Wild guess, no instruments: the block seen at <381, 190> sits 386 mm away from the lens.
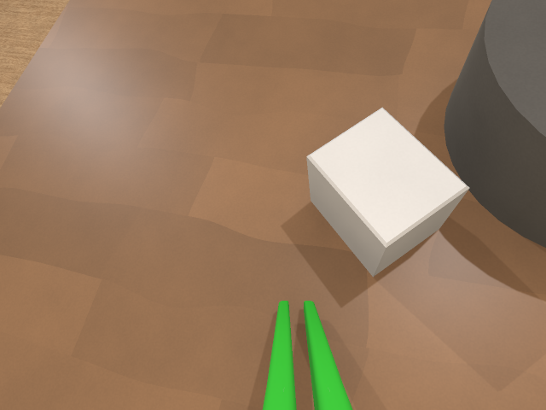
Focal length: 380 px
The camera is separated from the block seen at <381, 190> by 119 mm.
